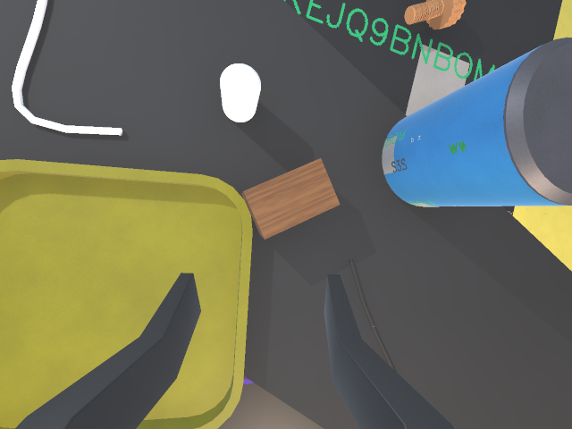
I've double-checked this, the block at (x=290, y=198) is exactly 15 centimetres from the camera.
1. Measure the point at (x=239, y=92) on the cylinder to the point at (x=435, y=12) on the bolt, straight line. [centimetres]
14 centimetres
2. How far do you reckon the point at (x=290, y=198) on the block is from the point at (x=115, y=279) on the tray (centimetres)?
11 centimetres
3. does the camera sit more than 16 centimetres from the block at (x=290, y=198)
nope
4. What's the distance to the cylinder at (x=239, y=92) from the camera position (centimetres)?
14 centimetres
